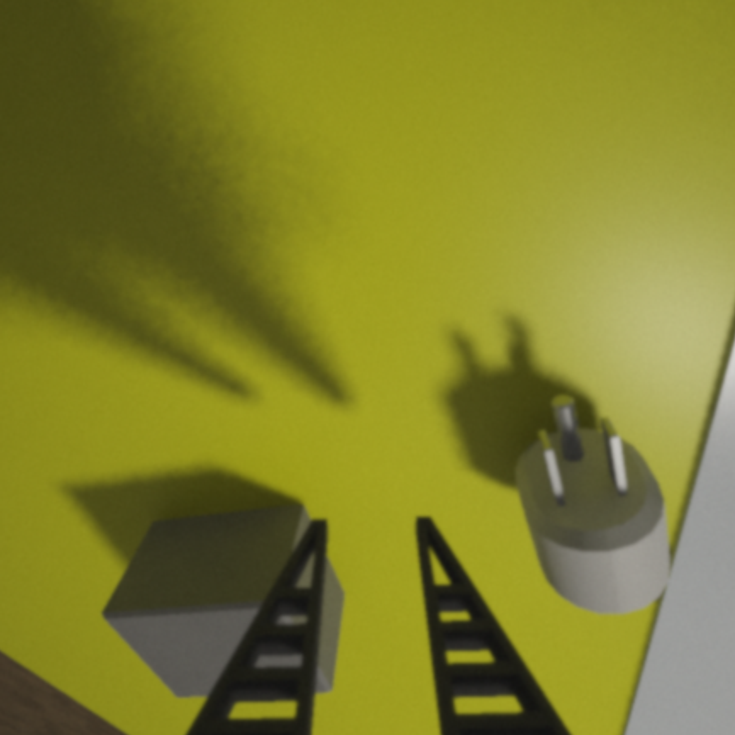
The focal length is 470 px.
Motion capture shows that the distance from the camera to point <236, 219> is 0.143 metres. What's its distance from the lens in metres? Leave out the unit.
0.143
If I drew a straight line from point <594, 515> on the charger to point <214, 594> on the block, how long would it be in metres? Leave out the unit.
0.138
